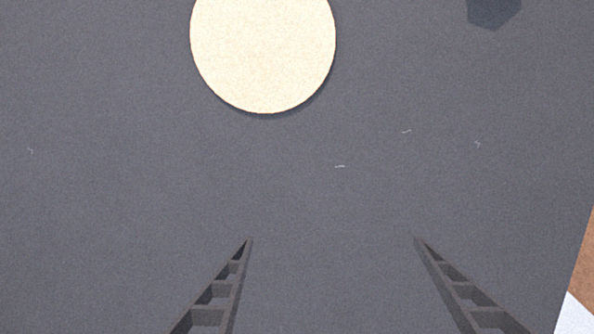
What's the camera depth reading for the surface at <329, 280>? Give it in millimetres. 288 millimetres
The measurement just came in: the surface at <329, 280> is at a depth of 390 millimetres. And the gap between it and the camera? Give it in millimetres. 390 millimetres
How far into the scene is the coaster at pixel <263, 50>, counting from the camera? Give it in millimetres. 300 millimetres
